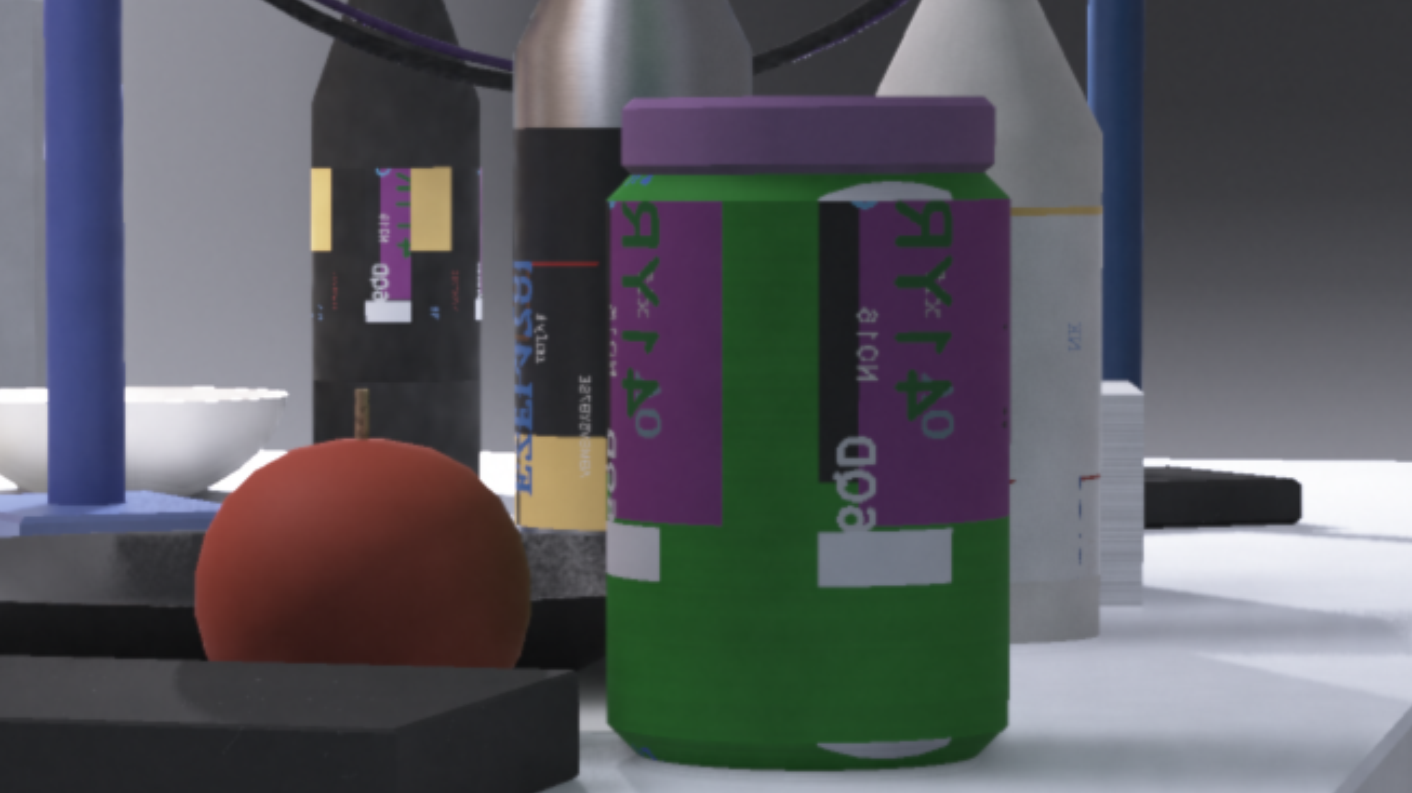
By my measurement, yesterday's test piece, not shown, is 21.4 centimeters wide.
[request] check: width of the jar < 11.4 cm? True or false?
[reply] true
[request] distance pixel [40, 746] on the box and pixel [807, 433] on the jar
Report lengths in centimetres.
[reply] 17.6
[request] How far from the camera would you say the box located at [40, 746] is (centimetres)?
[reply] 98.4
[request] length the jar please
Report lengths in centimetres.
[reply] 12.9
